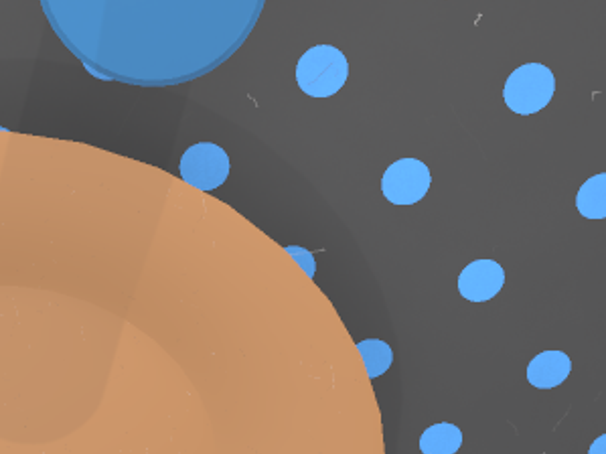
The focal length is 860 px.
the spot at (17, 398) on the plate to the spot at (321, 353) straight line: 8 centimetres
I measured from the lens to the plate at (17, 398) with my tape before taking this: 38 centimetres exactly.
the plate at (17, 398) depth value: 38 centimetres
